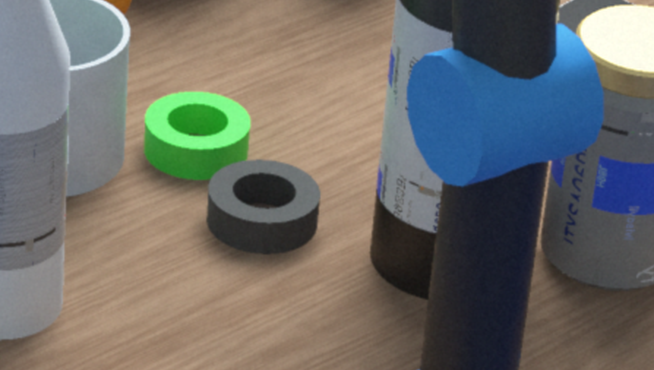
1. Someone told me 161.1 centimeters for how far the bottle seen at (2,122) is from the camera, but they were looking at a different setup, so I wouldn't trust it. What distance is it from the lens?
About 123 centimeters
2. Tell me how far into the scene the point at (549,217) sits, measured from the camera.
About 136.9 centimeters
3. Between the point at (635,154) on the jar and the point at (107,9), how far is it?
About 28.5 centimeters
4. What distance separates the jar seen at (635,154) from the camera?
About 131.7 centimeters
